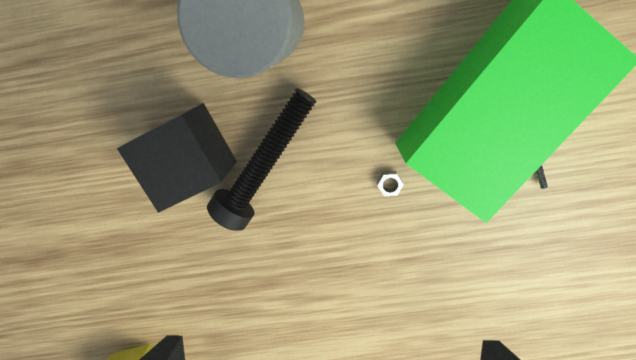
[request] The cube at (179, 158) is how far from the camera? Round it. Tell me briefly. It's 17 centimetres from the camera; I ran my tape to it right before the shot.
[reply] The camera is separated from the cube at (179, 158) by 17 centimetres.
